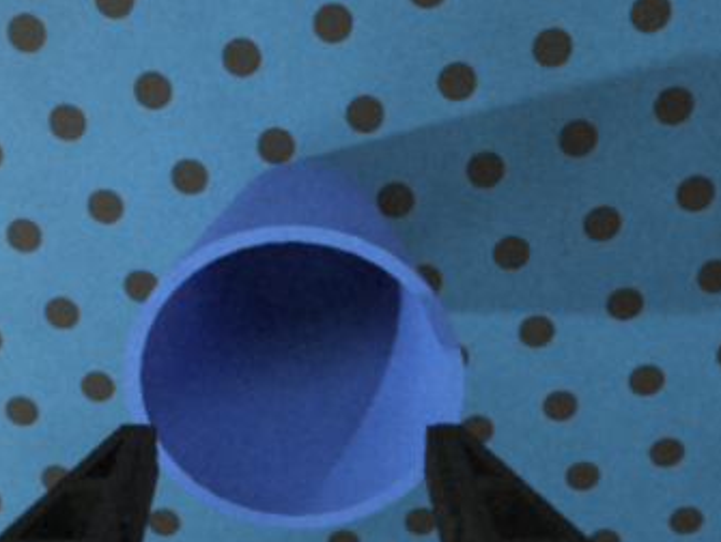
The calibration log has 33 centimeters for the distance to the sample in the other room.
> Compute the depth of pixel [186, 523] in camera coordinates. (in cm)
I'd estimate 27.7 centimeters.
